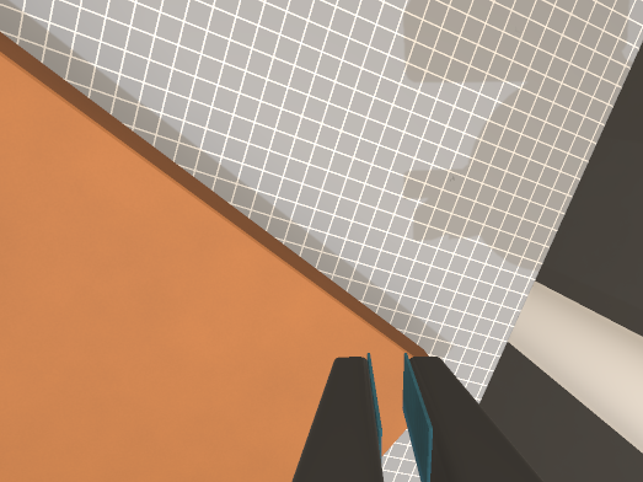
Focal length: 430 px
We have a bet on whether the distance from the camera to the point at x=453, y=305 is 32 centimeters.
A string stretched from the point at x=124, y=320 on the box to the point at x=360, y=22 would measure 15 centimeters.
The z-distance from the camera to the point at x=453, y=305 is 21.6 centimeters.
